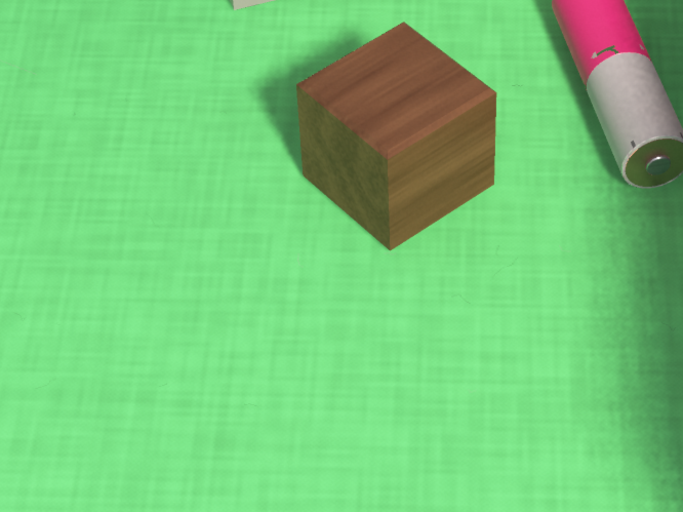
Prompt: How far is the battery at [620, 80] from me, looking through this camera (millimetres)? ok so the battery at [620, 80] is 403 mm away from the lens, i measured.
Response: 403 mm

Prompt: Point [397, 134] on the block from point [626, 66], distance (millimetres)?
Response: 57 mm

